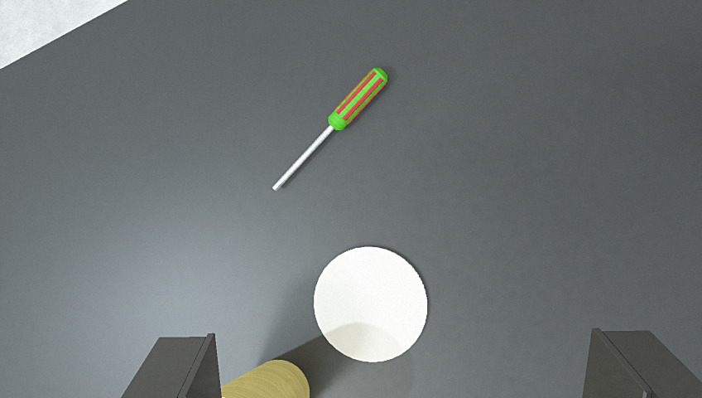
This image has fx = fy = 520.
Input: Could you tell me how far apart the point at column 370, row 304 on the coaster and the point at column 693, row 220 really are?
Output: 237 millimeters.
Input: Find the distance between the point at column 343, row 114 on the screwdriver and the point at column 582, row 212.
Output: 190 millimeters.
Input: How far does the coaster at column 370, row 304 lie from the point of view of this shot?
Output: 402 millimeters.
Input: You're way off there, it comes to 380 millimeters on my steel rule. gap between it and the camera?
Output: 380 millimeters.
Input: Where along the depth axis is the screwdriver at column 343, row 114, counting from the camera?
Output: 374 millimeters.
